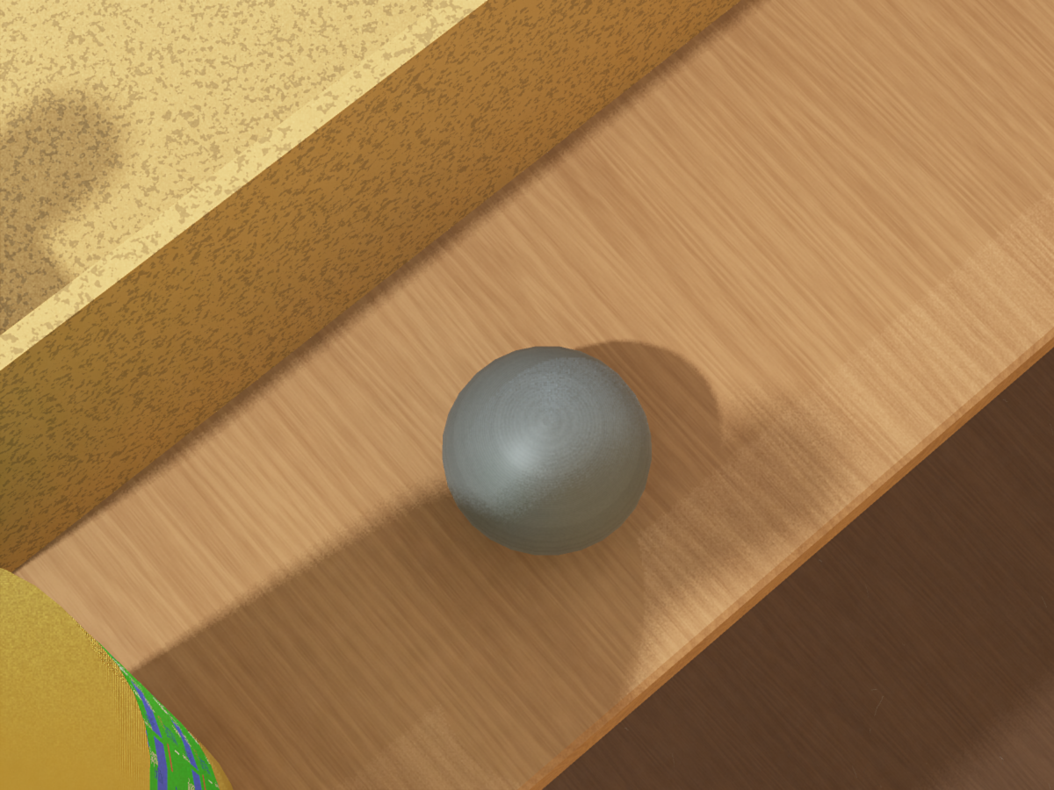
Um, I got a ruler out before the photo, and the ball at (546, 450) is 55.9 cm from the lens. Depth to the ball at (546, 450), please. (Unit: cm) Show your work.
Distance from the camera ~ 55.9 cm (from the question)
No estimate is needed, so the answer is 55.9 cm.
